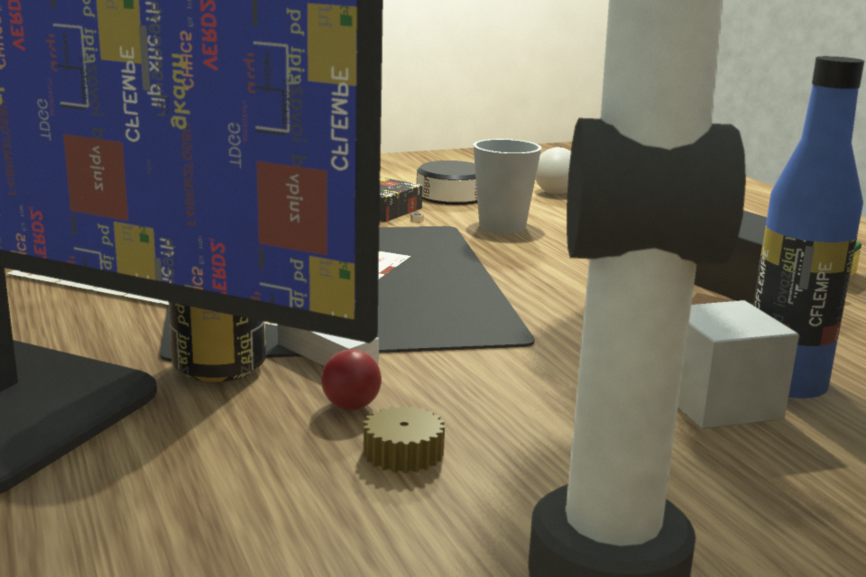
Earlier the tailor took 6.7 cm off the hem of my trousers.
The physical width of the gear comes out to 4.8 cm.
